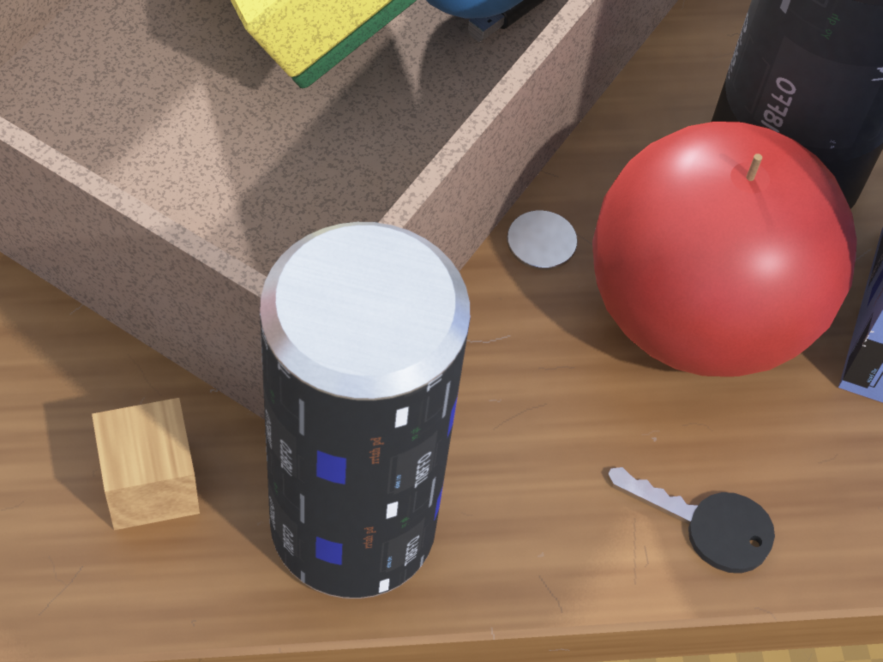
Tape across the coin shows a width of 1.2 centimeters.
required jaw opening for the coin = 1.2 centimeters.
